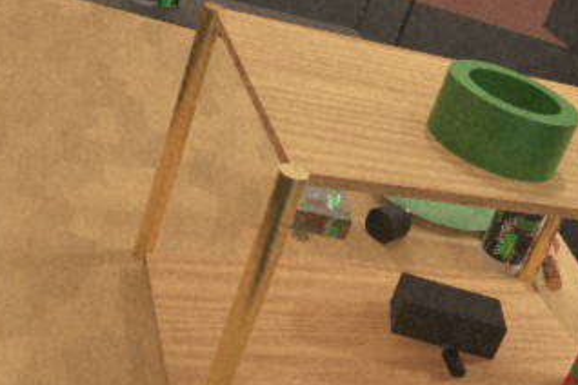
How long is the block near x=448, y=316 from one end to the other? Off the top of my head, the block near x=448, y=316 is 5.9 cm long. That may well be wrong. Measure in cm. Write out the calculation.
Distance from the camera ≈ 83.0 cm
Opposite edges: (392, 301), (504, 331)
Size in pixels = √((504 − 392)² + (331 − 301)²) = 116 px
Focal length ≈ 840 px
Actual size = distance from the camera × size in pixels / focal length = 83.0 × 116 / 840 = 11.5 cm
